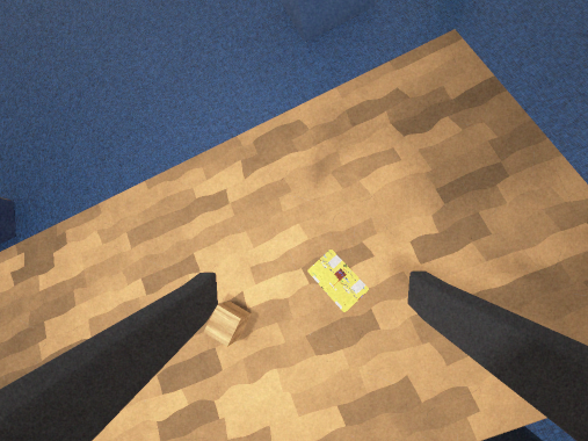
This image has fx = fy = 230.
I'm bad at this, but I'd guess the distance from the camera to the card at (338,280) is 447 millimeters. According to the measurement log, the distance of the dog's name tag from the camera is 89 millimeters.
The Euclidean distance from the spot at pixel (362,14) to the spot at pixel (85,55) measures 2251 millimeters.
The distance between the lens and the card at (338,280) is 368 millimeters.
